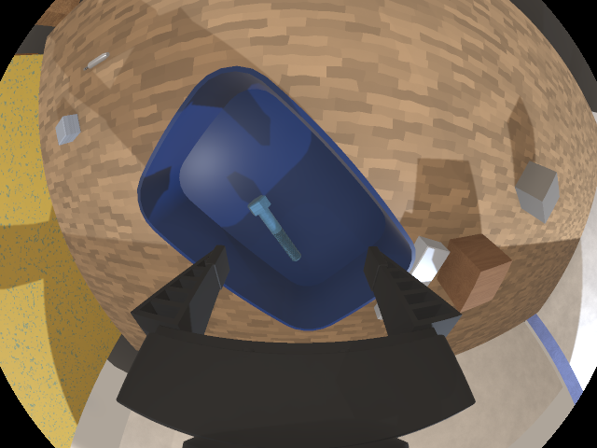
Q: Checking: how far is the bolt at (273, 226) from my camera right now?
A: 166 millimeters.
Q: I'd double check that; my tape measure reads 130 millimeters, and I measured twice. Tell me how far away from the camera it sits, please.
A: 130 millimeters.
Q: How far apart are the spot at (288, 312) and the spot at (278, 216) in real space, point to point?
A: 67 millimeters.
